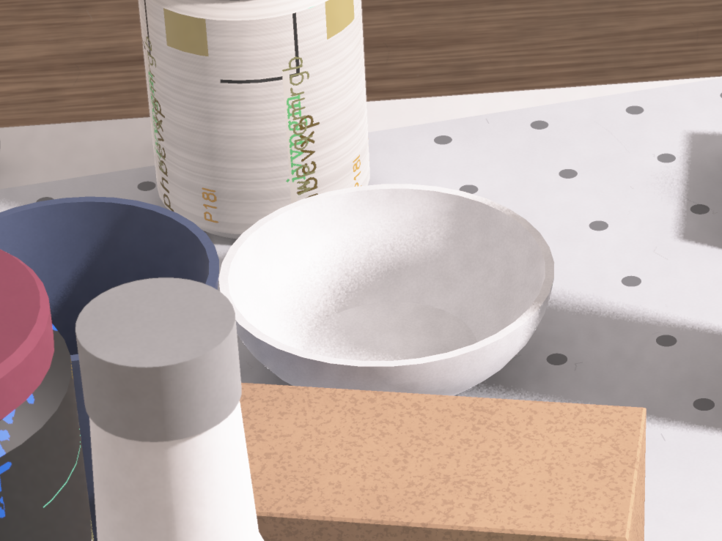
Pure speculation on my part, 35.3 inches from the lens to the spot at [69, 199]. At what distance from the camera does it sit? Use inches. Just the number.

32.2

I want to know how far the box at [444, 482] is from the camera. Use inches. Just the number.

28.9

